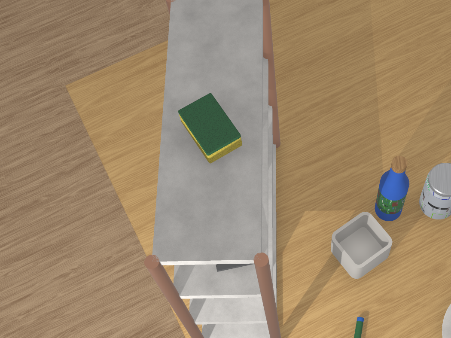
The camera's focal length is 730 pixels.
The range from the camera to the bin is 1.59 meters.
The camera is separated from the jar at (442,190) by 1.49 meters.
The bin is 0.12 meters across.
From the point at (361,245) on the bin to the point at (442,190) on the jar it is 0.23 meters.
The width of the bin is 0.12 meters.
